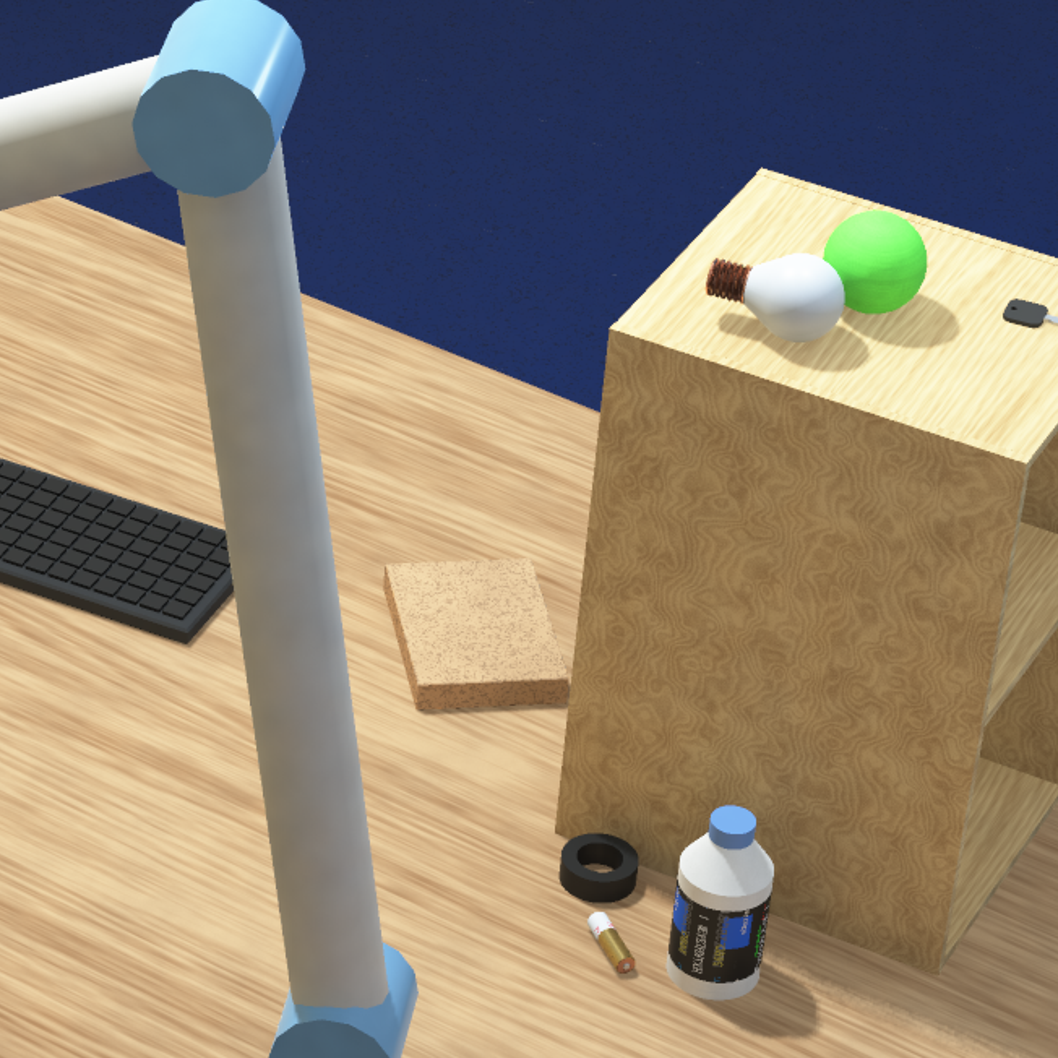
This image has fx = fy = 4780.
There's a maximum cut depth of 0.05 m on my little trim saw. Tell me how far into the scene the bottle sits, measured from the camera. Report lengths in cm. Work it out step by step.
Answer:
Actual size ≈ 6.0 cm
Edge pixels: (676, 896), (768, 909)
Size in the image = √((768 - 676)² + (909 - 896)²) = 93 px
Distance = focal length × actual size / size in the image = 4780 × 6.0 / 93 = 308.4 cm
